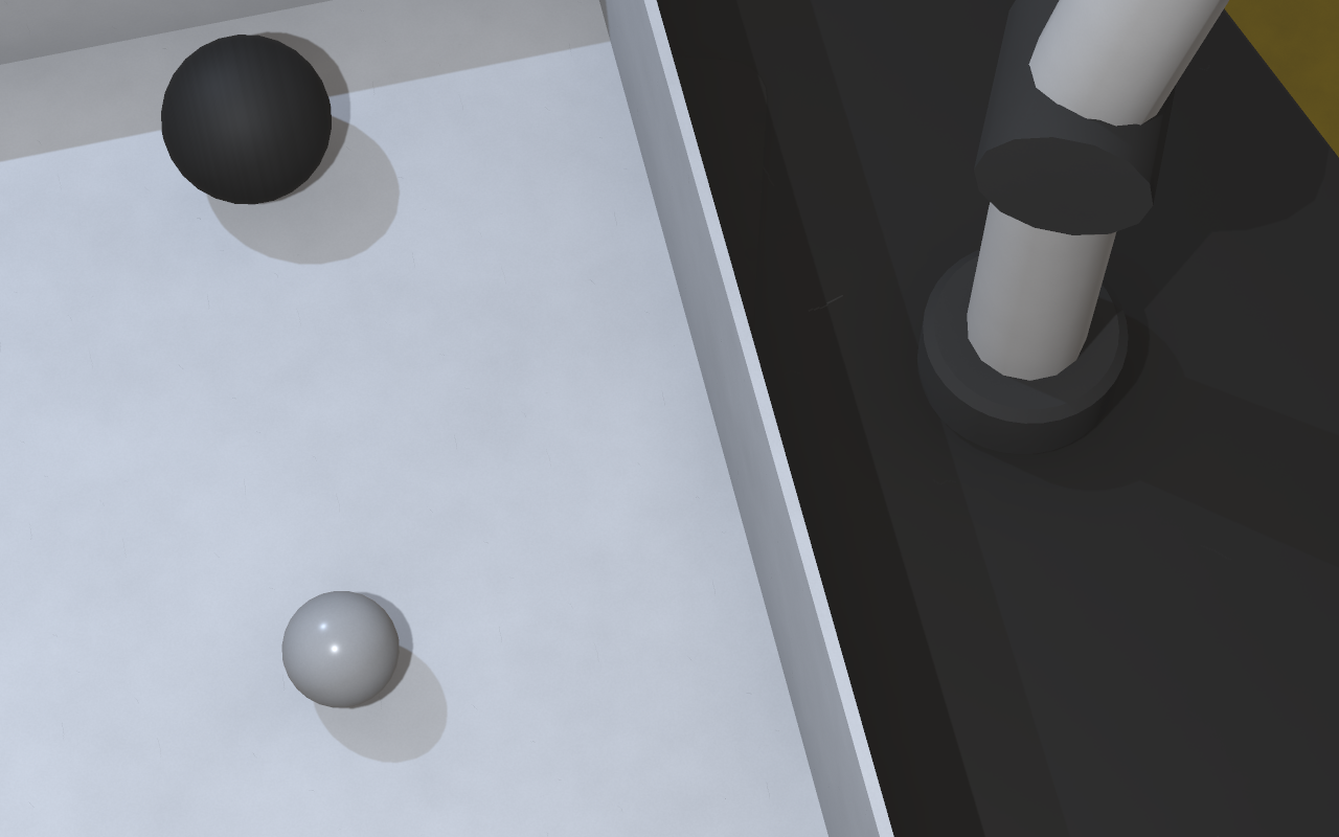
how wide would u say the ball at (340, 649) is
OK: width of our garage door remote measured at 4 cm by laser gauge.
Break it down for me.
Depth: about 111.3 cm
Opposite edges: (299, 690), (382, 607)
Size in the image = sqrt((382 - 299)^2 + (690 - 607)^2) = 117 px
Focal length: about 3070 px
Physical size = depth * size in the image / focal length = 111.3 * 117 / 3070 = 4.2 cm
